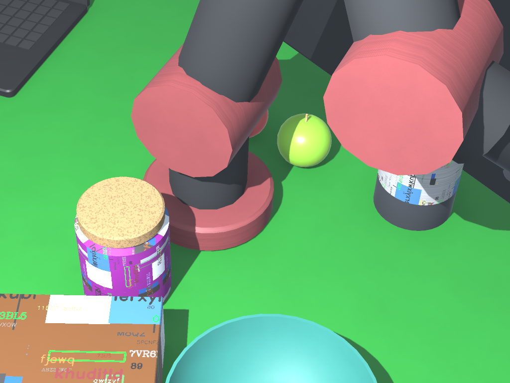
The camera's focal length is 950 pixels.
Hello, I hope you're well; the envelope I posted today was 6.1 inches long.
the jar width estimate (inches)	3.4
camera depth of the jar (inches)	33.6
